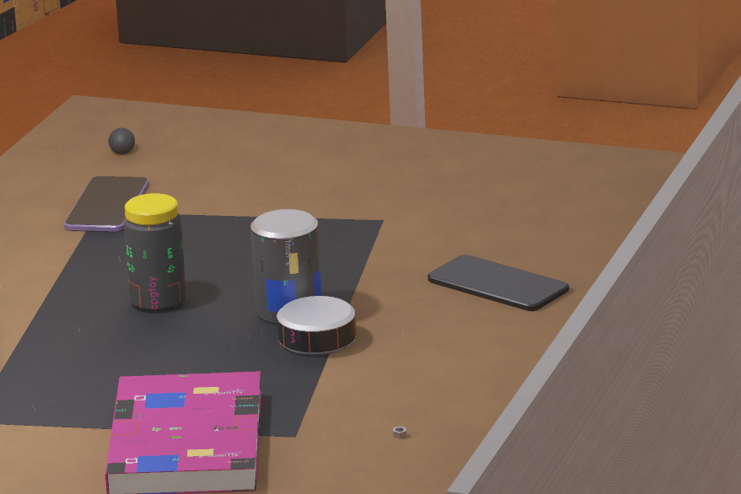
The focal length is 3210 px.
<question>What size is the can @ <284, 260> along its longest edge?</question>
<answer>approx. 10 centimeters</answer>
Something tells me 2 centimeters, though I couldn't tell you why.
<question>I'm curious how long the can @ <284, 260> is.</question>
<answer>approx. 10 centimeters</answer>
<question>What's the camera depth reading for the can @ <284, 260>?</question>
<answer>approx. 350 centimeters</answer>
